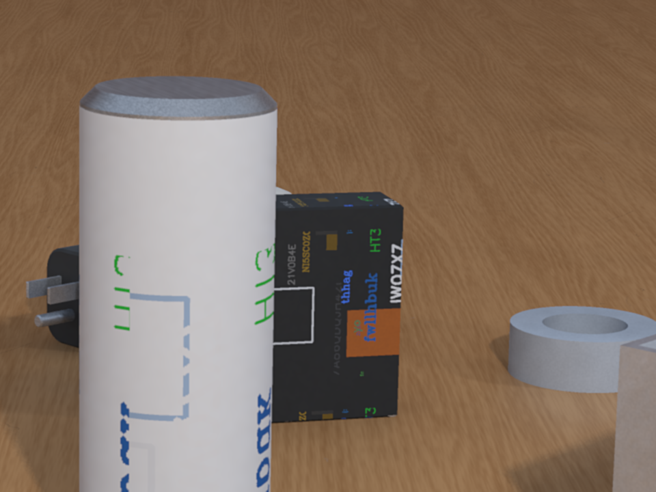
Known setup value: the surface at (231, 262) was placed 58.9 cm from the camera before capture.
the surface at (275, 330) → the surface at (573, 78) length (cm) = 95.4
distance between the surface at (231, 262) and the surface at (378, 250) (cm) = 17.7
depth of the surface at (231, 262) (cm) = 58.9
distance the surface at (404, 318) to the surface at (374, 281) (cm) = 15.6
